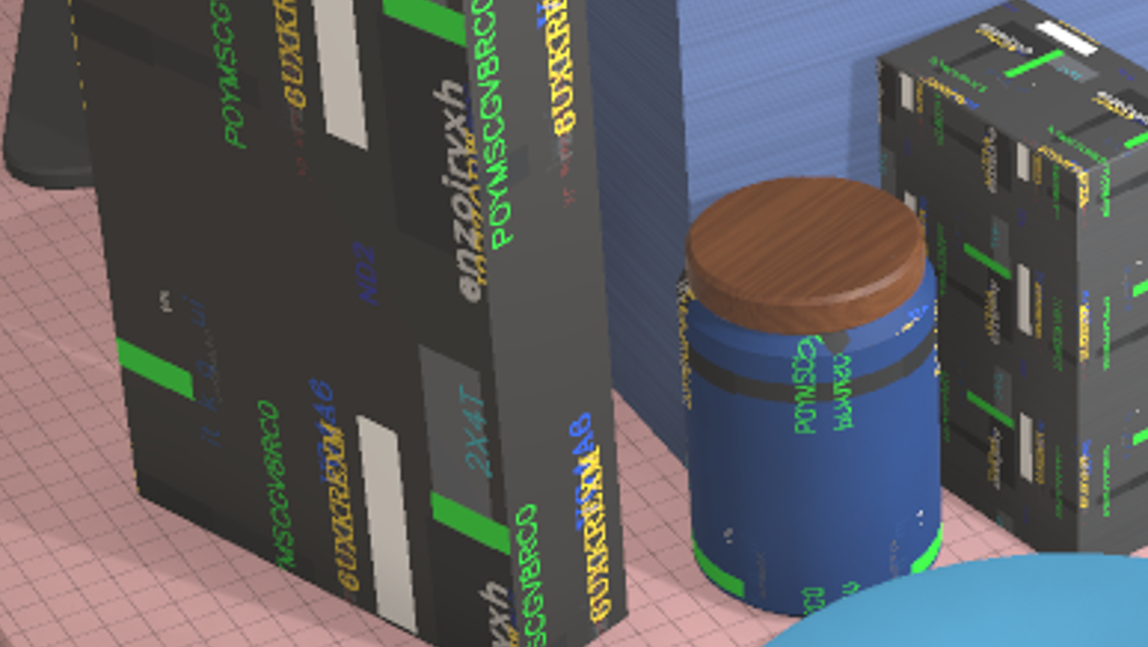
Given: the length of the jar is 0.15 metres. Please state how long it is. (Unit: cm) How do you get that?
Real size ~ 15.0 cm (from the question)
Answer: 15.0 cm
